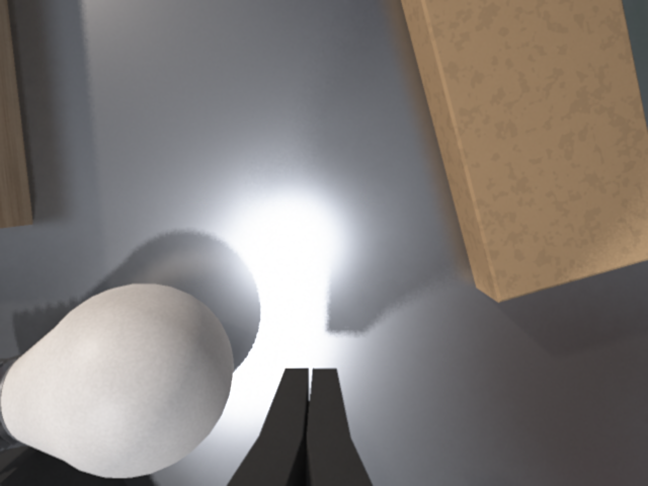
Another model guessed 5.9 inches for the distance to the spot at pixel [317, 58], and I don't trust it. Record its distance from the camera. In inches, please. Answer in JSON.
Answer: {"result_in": 5.2}
